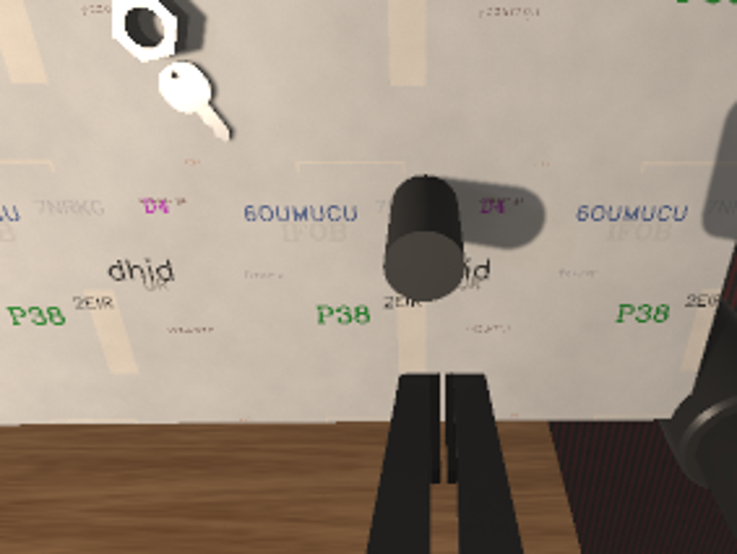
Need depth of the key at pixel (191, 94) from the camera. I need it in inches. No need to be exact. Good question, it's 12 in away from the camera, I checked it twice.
12 in
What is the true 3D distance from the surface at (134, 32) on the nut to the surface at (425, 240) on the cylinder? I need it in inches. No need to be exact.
7 in
